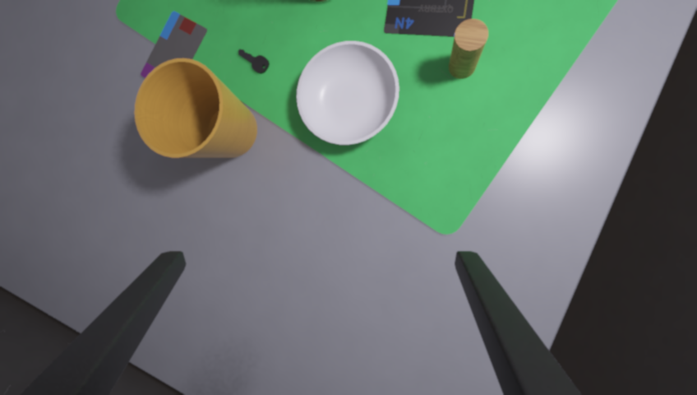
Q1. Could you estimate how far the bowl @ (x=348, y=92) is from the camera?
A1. The bowl @ (x=348, y=92) sits 368 mm from the camera.

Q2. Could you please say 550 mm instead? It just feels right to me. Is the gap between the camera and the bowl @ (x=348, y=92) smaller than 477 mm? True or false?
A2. true

